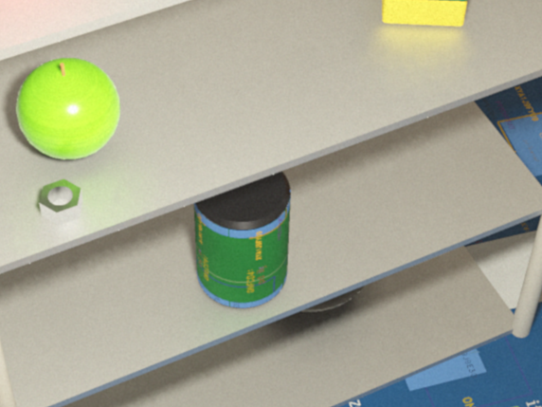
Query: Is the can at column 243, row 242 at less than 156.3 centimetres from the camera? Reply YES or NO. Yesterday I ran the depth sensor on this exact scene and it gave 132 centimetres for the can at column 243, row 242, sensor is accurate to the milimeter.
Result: YES.
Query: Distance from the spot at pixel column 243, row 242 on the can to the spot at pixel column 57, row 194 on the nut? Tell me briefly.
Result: 21.4 centimetres
